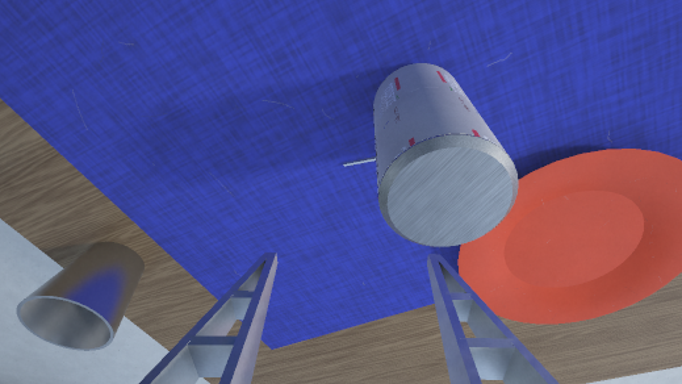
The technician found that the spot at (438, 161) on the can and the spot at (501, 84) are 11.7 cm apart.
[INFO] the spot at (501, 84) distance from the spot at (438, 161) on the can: 11.7 cm
